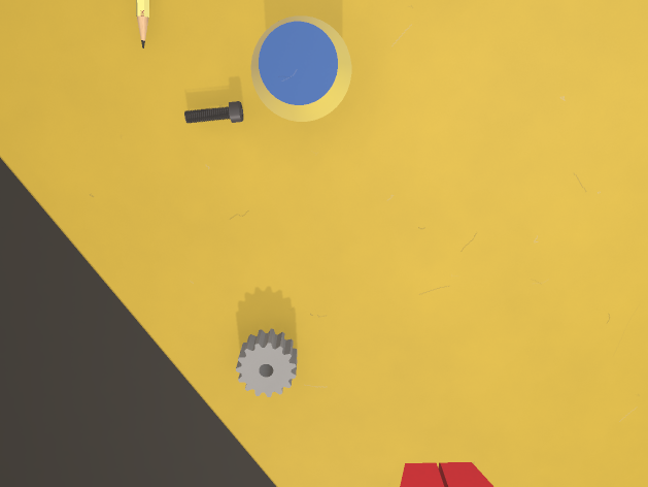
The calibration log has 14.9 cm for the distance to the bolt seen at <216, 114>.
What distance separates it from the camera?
14.9 cm

